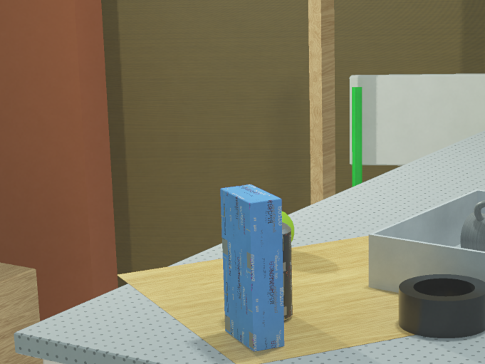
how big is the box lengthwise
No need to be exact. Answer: 0.2 metres
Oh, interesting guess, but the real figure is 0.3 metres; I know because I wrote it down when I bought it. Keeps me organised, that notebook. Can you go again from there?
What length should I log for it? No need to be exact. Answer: 0.3 metres
